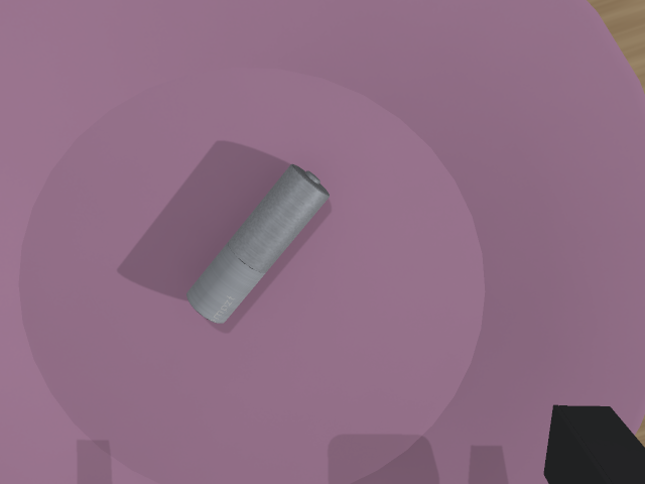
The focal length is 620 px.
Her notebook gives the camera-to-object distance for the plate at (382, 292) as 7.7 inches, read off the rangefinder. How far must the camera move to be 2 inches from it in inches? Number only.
5.7

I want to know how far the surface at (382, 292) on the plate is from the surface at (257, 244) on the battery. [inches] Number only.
1.8

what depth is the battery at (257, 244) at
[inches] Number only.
6.9

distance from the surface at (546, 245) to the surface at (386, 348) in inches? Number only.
2.3

